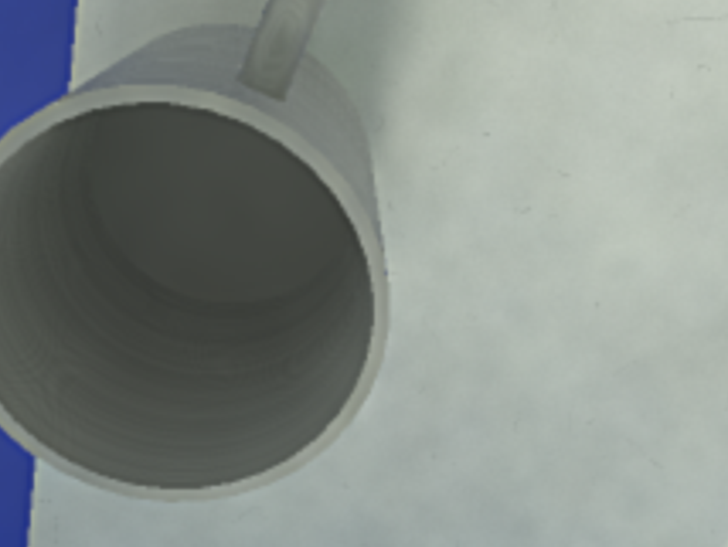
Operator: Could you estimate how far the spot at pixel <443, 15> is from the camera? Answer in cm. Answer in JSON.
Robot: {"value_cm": 27.2}
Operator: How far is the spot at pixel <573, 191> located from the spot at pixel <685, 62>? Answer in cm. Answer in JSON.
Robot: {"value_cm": 4.6}
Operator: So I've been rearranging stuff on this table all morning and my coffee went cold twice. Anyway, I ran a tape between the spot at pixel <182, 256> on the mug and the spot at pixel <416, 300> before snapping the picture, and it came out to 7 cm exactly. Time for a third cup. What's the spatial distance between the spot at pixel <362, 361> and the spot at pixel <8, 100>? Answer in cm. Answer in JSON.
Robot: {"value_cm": 14.6}
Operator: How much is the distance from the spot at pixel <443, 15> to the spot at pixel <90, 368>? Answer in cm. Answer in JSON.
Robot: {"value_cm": 13.1}
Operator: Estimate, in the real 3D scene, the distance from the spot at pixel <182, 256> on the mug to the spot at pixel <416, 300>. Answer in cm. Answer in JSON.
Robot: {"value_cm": 7}
